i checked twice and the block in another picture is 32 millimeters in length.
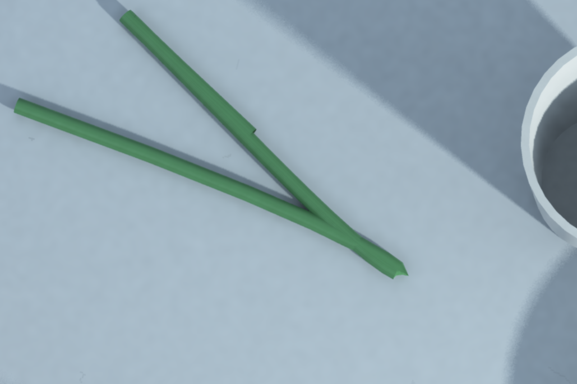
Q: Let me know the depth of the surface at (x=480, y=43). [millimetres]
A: The depth of the surface at (x=480, y=43) is 1162 millimeters.
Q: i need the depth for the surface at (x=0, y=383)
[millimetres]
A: The distance between the lens and the surface at (x=0, y=383) is 1140 millimeters.
